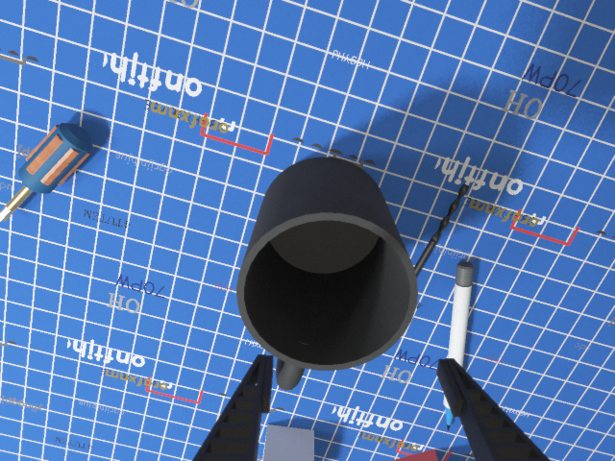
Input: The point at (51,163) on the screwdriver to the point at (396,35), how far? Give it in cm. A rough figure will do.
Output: ~18 cm
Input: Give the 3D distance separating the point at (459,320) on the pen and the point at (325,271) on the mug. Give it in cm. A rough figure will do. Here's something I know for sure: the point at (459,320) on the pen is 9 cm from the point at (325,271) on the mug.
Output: 9 cm
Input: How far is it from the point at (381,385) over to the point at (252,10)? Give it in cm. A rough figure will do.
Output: ~25 cm
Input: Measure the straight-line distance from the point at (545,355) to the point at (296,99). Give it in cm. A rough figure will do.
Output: ~23 cm
